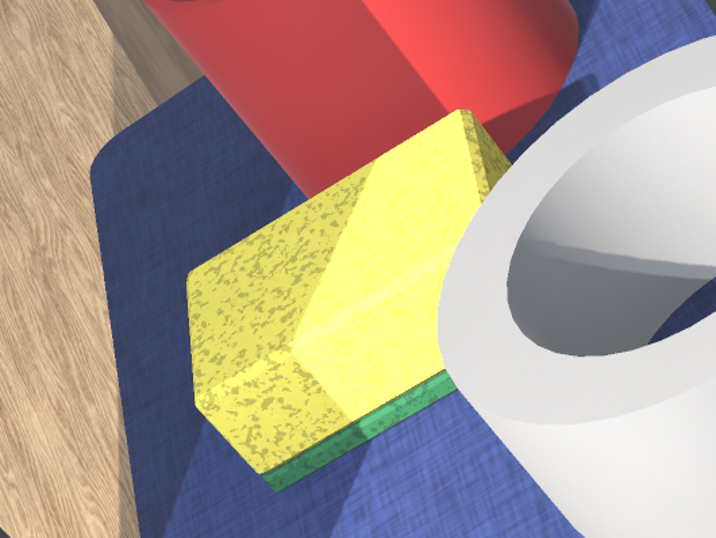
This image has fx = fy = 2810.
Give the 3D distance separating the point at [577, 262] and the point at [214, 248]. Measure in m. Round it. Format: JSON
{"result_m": 0.18}

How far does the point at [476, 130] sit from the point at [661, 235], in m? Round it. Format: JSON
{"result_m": 0.07}

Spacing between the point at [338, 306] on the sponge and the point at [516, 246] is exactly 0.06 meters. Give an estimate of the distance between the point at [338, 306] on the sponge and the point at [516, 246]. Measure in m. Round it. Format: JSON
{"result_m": 0.06}

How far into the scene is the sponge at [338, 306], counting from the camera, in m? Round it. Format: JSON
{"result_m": 0.62}

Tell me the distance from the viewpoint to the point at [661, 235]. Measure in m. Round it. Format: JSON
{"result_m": 0.6}

